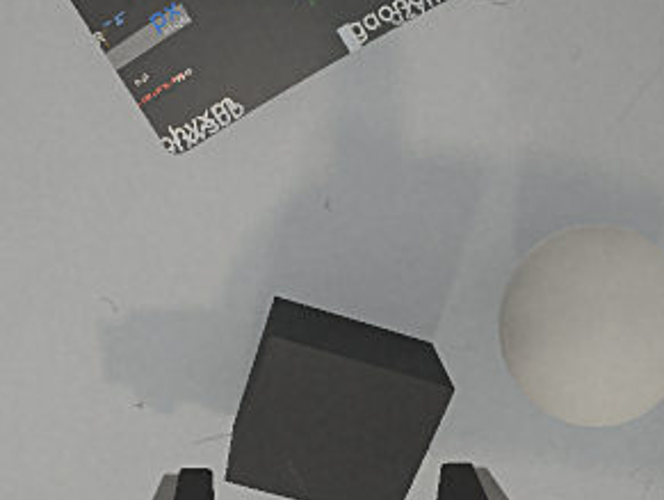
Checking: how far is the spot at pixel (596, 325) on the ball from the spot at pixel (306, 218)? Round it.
7 centimeters
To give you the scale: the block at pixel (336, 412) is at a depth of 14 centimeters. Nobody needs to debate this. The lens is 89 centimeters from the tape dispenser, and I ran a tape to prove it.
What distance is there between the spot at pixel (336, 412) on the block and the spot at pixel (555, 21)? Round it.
10 centimeters
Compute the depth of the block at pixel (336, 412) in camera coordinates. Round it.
14 centimeters
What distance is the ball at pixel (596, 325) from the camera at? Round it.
12 centimeters
